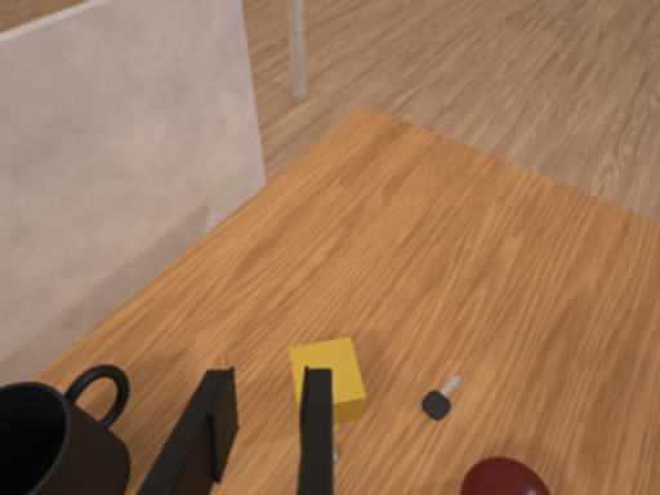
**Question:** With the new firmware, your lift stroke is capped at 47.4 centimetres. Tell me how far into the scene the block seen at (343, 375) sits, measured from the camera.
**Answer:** Somewhere near 34 centimetres.

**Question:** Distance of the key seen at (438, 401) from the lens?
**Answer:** I'd estimate 37.8 centimetres.

